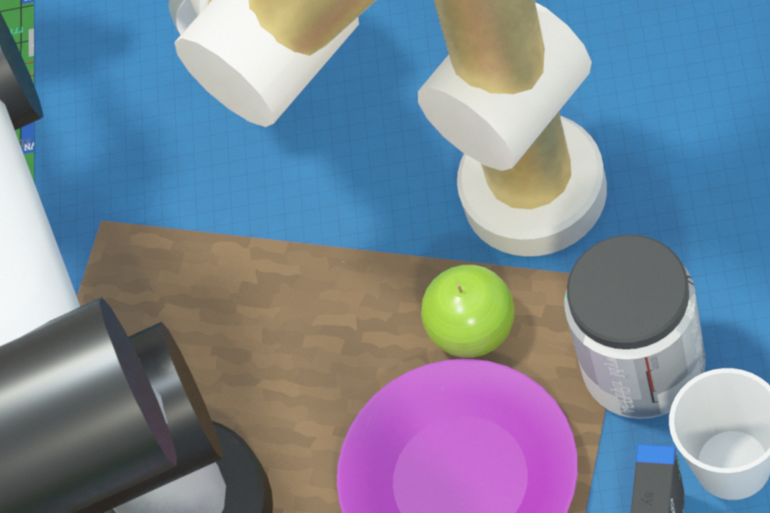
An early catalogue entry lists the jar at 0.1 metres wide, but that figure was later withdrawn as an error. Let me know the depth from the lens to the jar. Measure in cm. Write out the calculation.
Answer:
Physical span ≈ 8.6 cm
Opposite edges: (573, 342), (697, 311)
Apparent span = √((697 - 573)² + (342 - 311)²) = 128 px
Focal length ≈ 2110 px
Distance from the camera = focal length · physical span / apparent span = 2110 · 8.6 / 128 = 141.8 cm
